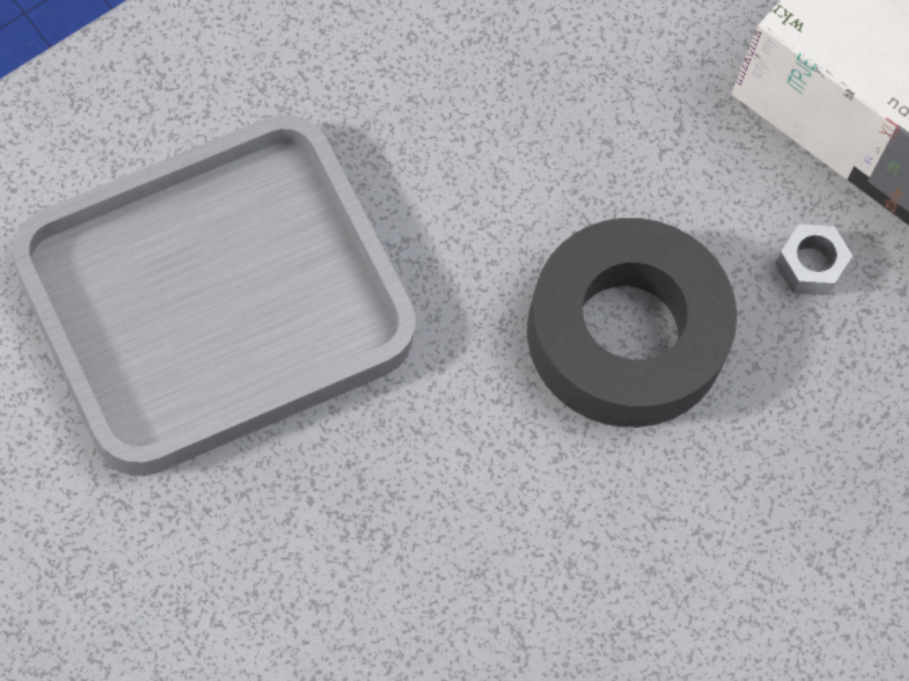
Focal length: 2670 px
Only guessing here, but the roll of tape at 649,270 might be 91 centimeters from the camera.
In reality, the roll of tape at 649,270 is 6.1 centimeters wide.
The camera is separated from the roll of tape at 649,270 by 82.2 centimeters.
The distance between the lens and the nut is 83.6 centimeters.
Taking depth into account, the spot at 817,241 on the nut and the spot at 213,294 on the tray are 19 centimeters apart.
